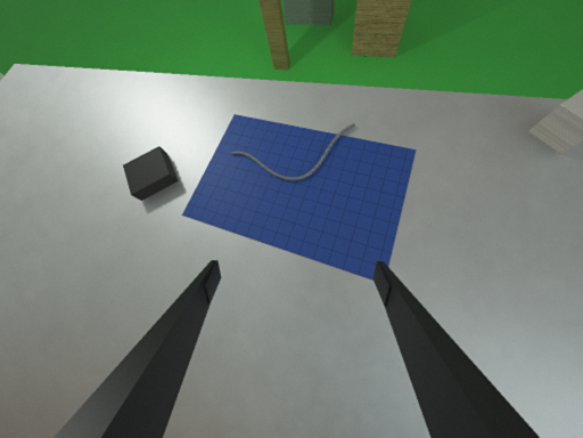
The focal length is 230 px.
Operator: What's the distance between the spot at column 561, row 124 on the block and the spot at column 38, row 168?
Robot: 983 millimeters
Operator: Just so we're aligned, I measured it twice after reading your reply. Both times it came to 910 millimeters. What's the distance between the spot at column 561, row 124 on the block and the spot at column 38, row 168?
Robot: 910 millimeters
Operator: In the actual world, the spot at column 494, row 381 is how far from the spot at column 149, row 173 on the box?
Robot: 559 millimeters
